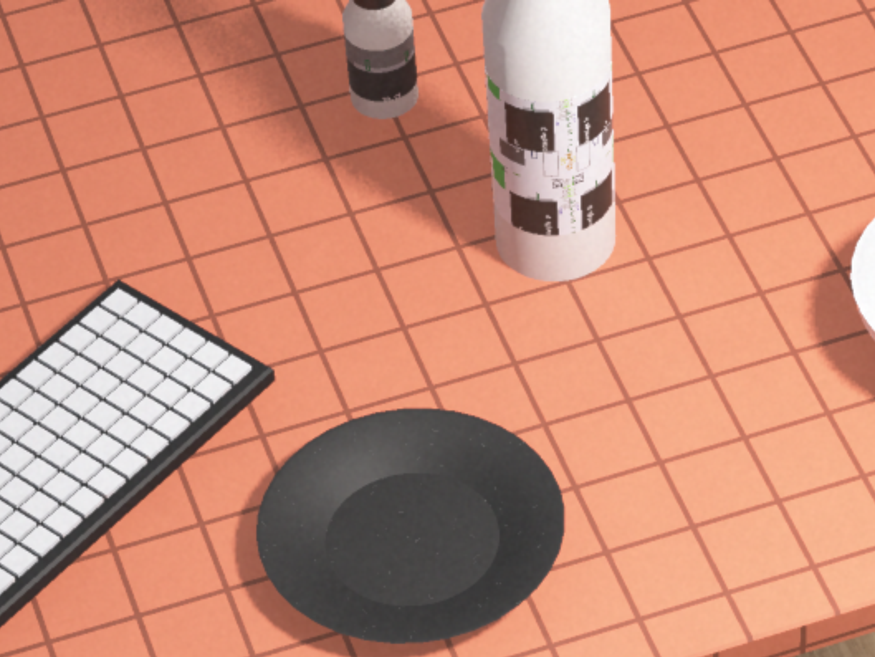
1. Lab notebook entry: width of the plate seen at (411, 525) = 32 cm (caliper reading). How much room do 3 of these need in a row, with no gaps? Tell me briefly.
That would be 96 cm.
